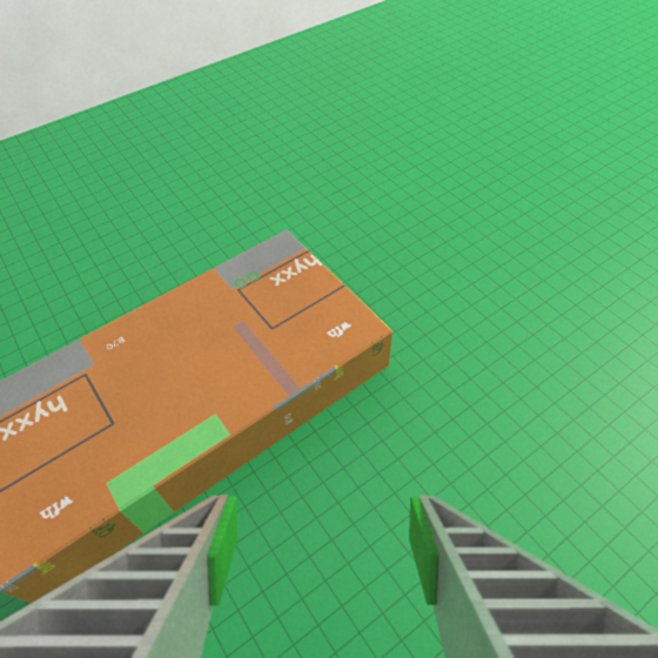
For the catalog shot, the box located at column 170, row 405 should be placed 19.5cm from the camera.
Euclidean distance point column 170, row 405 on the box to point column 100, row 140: 20.3cm.
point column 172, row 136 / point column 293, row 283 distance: 15.6cm.
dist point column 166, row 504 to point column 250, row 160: 19cm.
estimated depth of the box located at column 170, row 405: 17.5cm.
